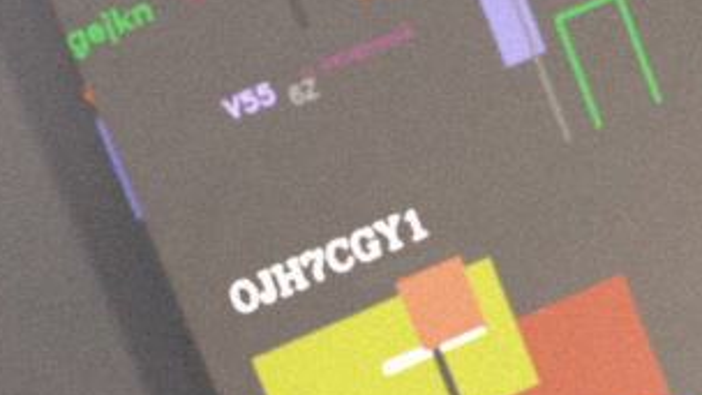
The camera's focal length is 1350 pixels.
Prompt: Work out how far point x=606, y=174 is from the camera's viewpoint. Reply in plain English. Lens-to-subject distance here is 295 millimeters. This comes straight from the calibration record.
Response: Relative to the camera, point x=606, y=174 sits at a depth of 295 millimeters.

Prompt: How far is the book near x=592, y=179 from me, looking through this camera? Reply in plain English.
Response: The z-distance from the camera to the book near x=592, y=179 is 295 millimeters.

